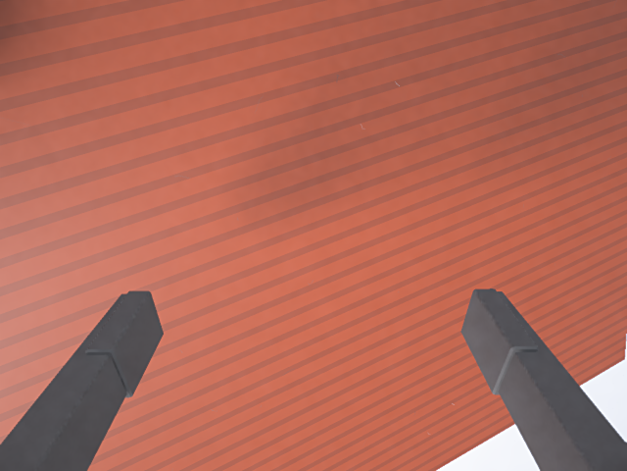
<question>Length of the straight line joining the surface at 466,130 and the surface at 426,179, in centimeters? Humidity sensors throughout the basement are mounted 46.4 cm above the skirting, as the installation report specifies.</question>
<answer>approximately 3.4 cm</answer>
